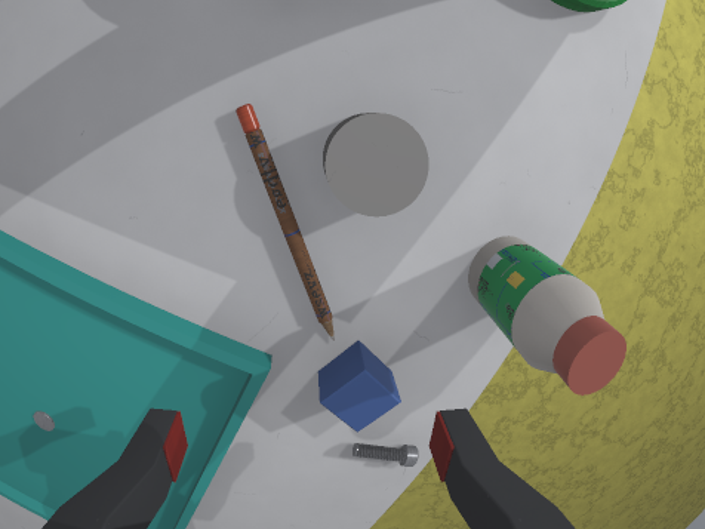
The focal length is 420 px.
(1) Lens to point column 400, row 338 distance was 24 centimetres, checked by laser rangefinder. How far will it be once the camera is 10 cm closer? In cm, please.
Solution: 14 cm
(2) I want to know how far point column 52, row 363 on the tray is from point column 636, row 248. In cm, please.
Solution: about 164.8 cm
